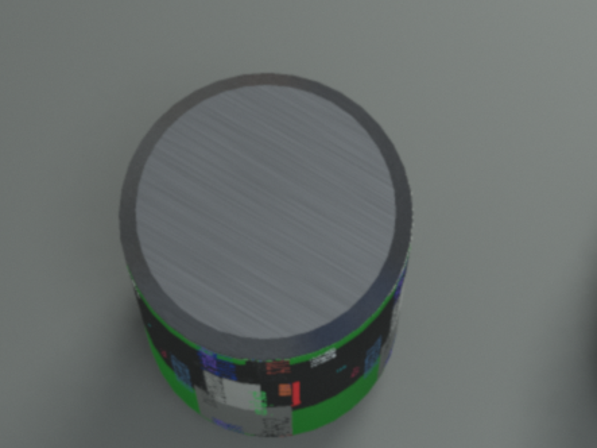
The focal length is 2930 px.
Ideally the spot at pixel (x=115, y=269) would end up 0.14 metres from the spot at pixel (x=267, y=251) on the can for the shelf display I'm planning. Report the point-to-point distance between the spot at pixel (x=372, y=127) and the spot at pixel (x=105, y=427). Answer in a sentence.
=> The distance is about 0.15 metres.
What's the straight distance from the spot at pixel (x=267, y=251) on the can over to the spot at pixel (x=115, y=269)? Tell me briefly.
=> About 0.13 metres.
